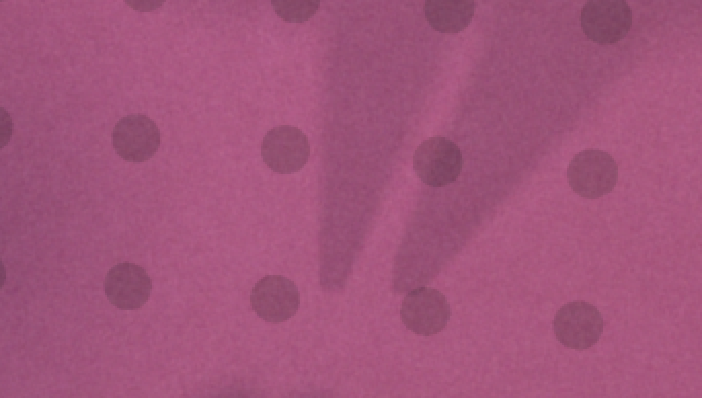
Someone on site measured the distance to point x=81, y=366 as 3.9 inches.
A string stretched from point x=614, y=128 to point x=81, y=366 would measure 2.4 inches.
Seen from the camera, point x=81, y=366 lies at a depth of 3.9 inches.
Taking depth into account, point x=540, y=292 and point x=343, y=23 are 1.4 inches apart.
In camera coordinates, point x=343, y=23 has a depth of 3.6 inches.
